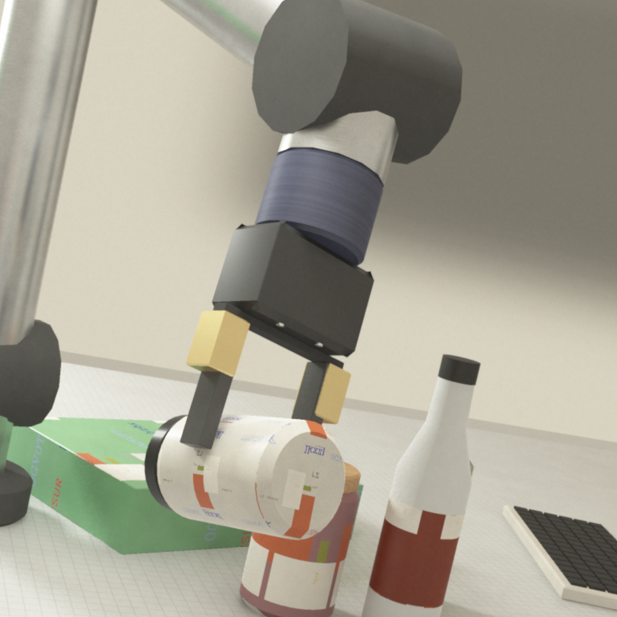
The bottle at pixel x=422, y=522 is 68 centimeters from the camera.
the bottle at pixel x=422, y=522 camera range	68 centimeters.
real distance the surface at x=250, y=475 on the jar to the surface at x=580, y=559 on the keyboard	54.2 centimeters.
